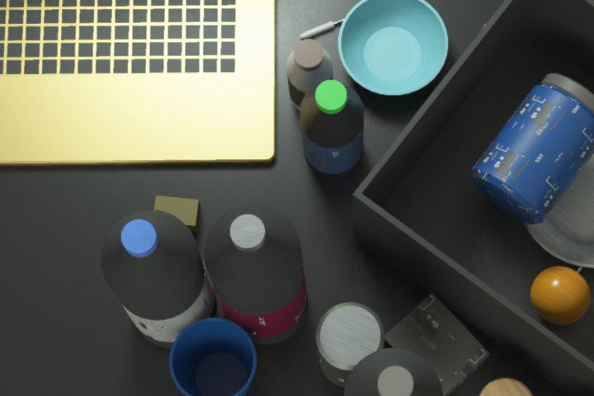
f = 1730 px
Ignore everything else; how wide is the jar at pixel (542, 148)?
Around 0.09m, I'd say.

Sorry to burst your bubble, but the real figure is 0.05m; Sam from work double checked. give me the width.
According to the information above, 0.05m.

